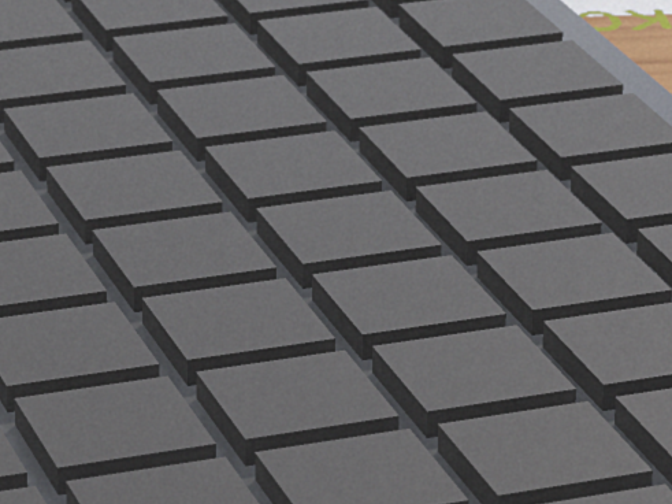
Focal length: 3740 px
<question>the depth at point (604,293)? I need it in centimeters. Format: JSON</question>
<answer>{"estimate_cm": 39.6}</answer>
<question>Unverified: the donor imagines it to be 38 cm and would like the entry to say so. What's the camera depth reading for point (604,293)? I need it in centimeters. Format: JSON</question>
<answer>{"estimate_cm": 39.6}</answer>
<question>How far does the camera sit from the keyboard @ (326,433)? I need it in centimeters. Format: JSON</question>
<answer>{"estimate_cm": 36.7}</answer>
